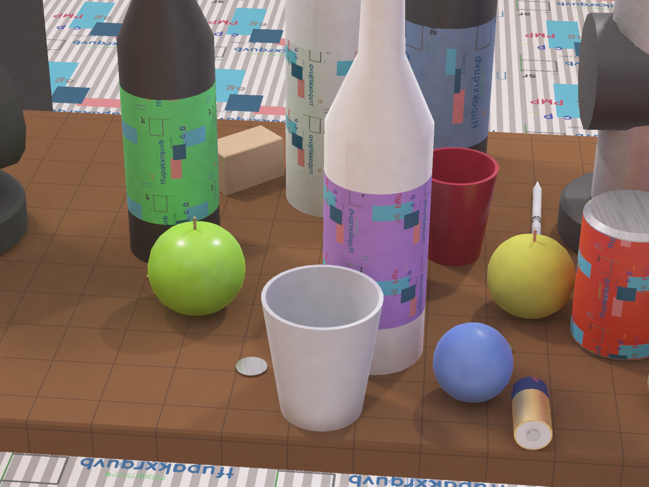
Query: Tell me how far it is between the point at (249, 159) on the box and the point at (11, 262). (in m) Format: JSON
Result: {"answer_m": 0.235}
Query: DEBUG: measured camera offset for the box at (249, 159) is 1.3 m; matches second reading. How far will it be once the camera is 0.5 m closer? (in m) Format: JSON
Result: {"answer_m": 0.8}
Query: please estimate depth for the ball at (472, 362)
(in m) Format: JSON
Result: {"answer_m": 1.001}
